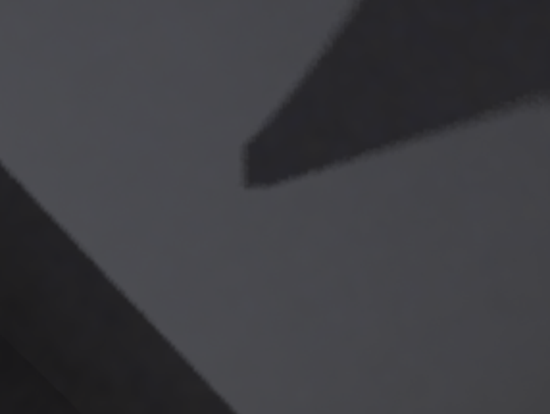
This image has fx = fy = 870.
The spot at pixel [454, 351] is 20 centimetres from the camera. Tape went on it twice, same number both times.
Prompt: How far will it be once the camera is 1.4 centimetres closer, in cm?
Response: 18.6 centimetres

